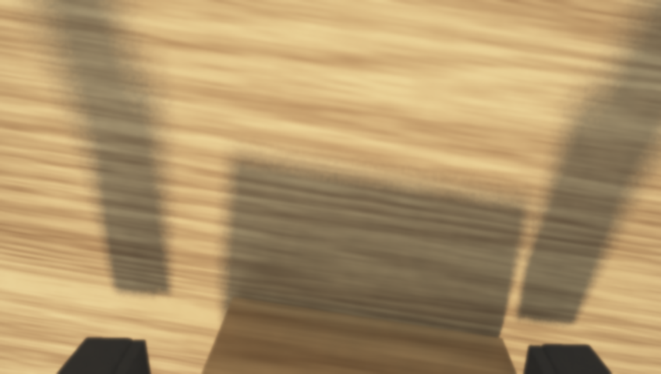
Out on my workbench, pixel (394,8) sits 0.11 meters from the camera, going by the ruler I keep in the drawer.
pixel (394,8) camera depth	0.11 meters.
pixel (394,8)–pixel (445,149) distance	0.034 meters.
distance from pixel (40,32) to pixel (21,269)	0.065 meters.
